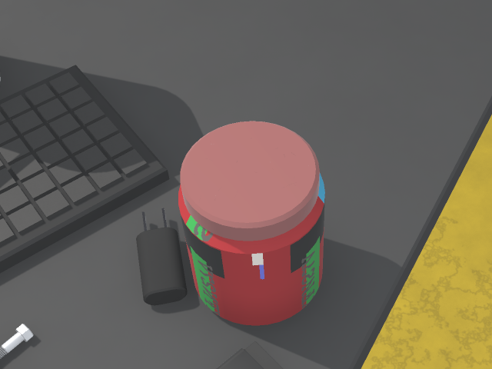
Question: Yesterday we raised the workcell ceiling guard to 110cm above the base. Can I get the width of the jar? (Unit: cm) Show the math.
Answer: Distance from the camera ≈ 42.8 cm
Opposite edges: (182, 223), (324, 223)
Apparent size = 324 - 182 = 142 px
Focal length ≈ 800 px
Physical size = distance from the camera × apparent size / focal length = 42.8 × 142 / 800 = 7.6 cm
